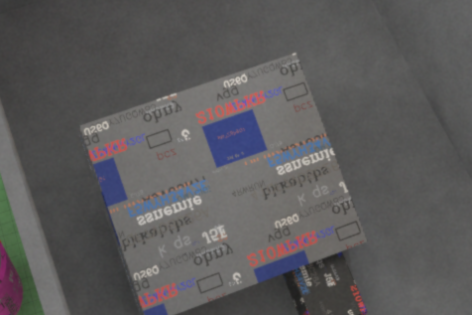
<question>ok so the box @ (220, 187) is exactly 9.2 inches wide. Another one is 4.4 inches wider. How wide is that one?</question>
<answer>13.6 inches</answer>
